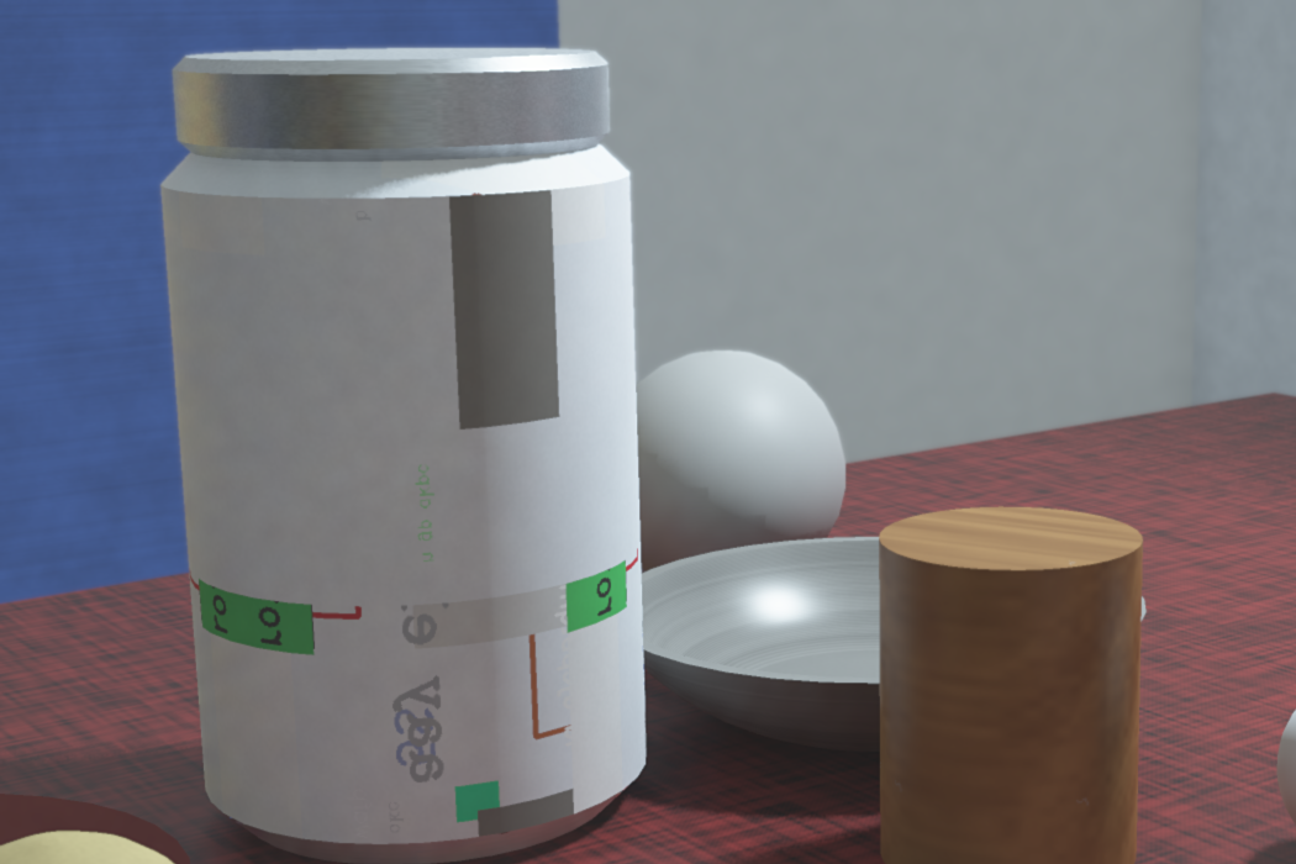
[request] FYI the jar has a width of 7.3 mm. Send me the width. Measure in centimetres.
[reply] About 7.3 cm, going by the photo. Is 7.3 mm a typo?
